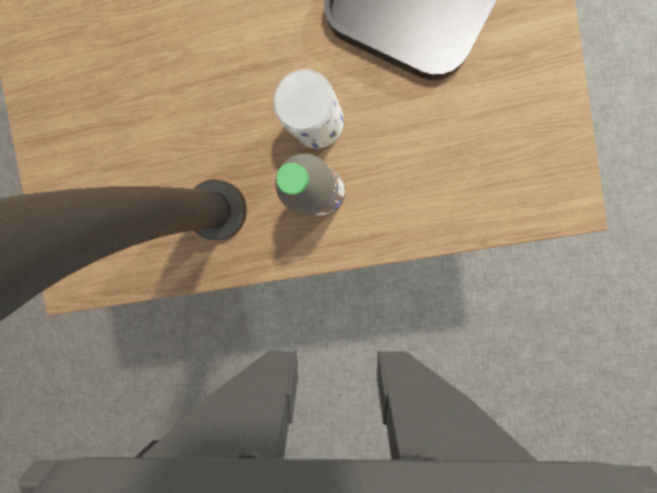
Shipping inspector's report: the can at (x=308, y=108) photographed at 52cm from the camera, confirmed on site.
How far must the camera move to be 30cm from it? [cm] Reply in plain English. That comes to 22cm.
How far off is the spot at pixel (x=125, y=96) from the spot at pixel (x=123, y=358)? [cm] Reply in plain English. It comes to 116.6cm.
